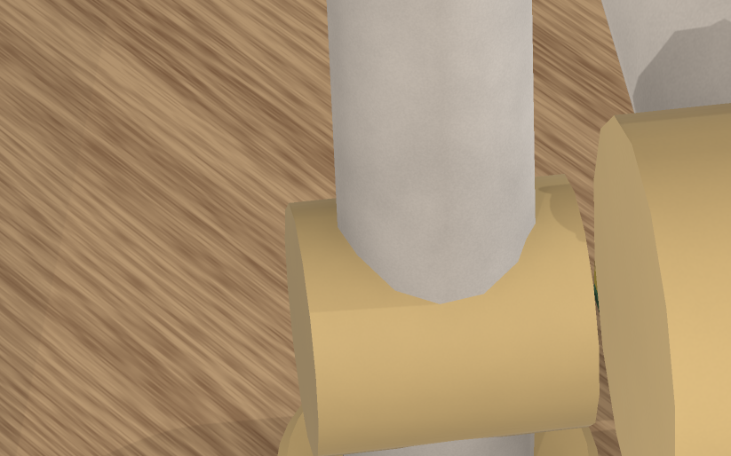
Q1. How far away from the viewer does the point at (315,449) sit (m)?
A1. 1.4 m

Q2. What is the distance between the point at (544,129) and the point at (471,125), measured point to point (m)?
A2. 0.31 m

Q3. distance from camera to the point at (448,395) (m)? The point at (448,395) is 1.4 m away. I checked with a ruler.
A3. 1.4 m

